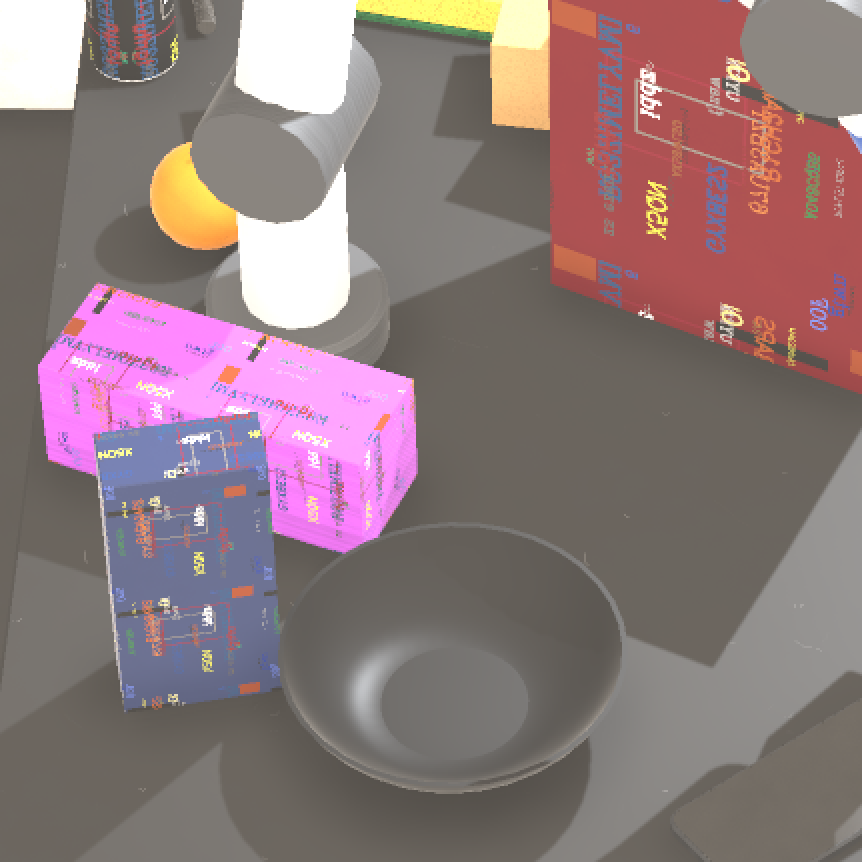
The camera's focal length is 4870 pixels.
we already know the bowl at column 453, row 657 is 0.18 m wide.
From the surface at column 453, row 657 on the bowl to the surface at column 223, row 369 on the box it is 0.2 m.
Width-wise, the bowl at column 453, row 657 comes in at 0.18 m.
